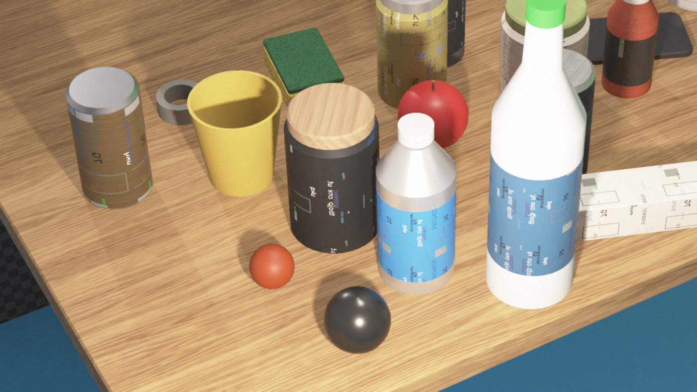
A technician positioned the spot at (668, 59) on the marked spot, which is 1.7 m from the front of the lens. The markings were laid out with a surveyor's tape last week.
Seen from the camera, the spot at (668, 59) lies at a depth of 1.7 m.
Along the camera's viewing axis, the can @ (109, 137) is 1.5 m out.
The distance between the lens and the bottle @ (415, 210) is 1.41 m.
